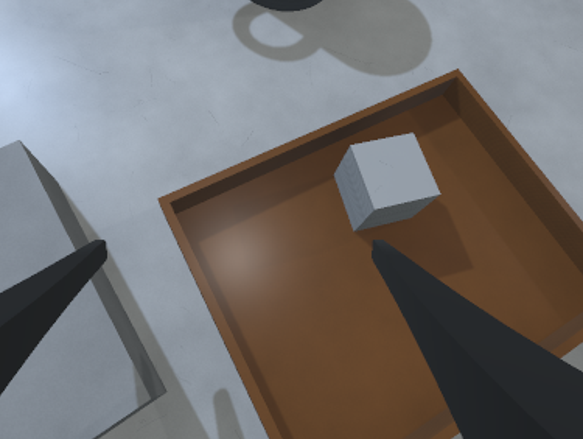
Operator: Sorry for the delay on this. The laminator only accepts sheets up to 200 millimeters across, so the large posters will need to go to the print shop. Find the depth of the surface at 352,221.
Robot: The distance between the lens and the surface at 352,221 is 249 millimeters.
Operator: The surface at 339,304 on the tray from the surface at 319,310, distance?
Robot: A straight line from the surface at 339,304 on the tray to the surface at 319,310 would be 12 millimeters long.
